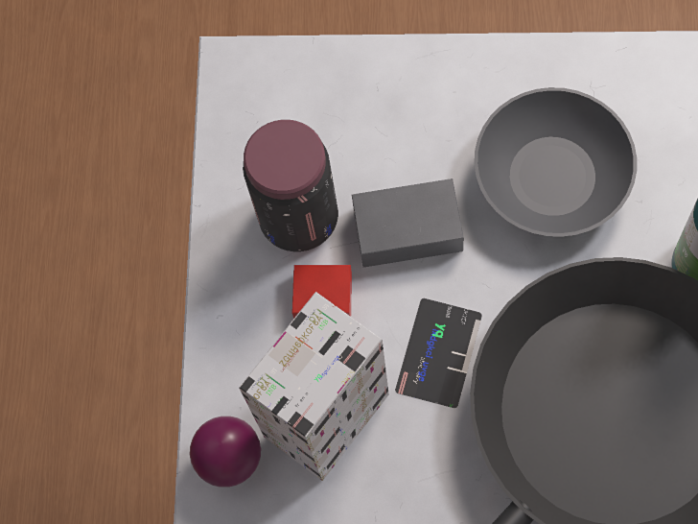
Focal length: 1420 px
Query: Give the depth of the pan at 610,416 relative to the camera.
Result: 1158 mm
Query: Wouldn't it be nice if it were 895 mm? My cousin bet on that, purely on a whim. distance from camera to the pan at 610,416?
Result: 1158 mm
